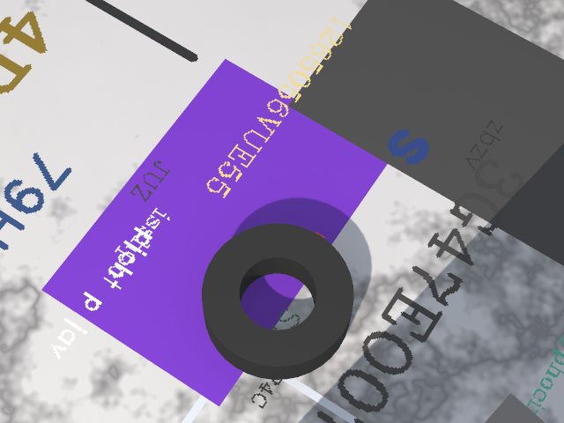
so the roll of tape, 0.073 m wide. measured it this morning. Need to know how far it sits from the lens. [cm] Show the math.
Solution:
Physical span ≈ 7.3 cm (as stated)
Opposite edges: (202, 301), (352, 301)
Apparent span = 352 - 202 = 150 px
Focal length ≈ 1150 px
Depth = focal length * physical span / apparent span = 1150 * 7.3 / 150 = 56.0 cm
